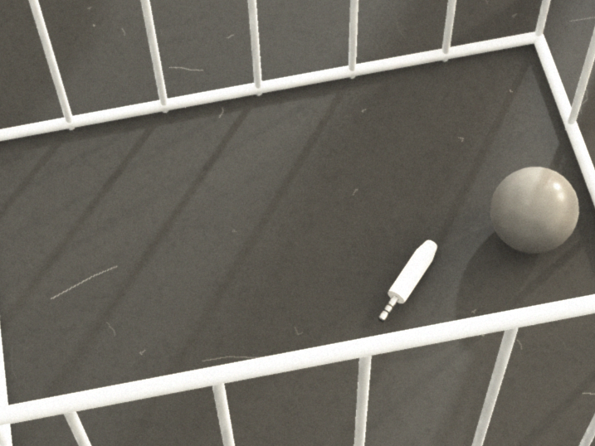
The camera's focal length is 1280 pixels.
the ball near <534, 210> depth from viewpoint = 58 cm.
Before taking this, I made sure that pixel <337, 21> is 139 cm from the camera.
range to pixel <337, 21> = 139 cm.
